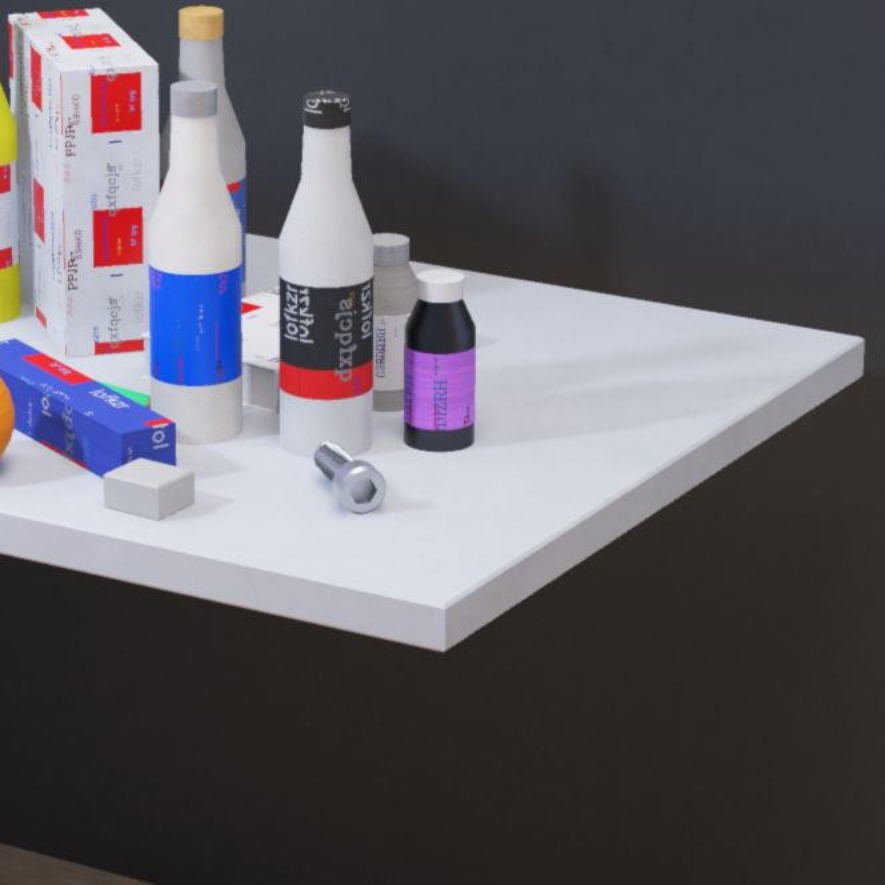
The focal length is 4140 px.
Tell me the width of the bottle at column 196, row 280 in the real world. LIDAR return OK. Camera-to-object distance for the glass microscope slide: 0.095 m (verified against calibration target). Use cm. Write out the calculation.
Distance ≈ 265.0 cm
Endpoints: (150, 263), (242, 262)
Size in pixels = √((242 − 150)² + (263 − 262)²) = 92 px
Real size = distance × size in pixels ÷ focal length = 265.0 × 92 ÷ 4140 = 5.9 cm
